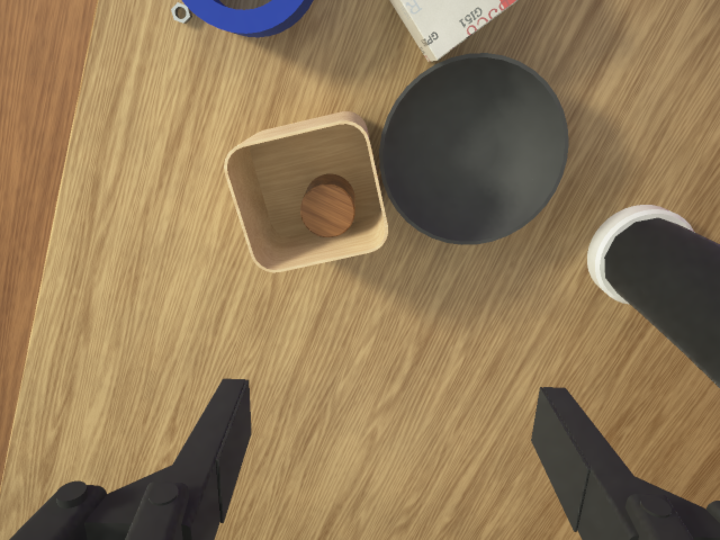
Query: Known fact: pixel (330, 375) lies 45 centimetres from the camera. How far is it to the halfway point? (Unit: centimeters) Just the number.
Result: 22.5
